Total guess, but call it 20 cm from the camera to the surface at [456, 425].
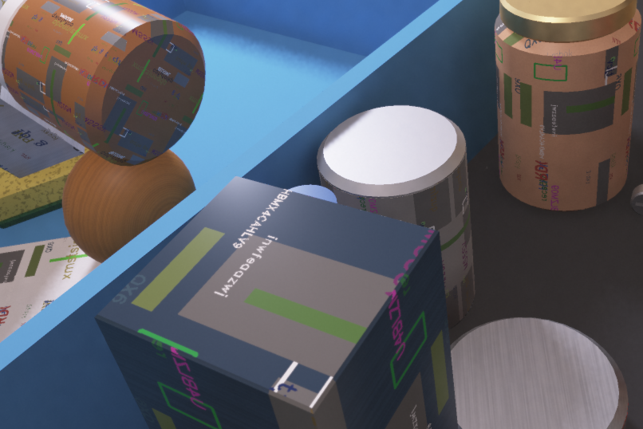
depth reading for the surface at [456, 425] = 28 cm
